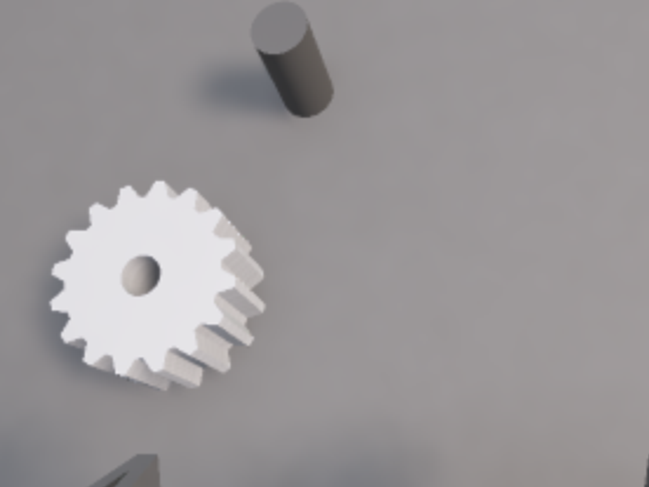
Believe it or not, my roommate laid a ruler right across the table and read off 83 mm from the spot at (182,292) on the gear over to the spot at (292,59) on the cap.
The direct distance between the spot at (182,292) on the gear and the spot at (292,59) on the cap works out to 83 mm.
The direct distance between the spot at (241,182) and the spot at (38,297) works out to 89 mm.
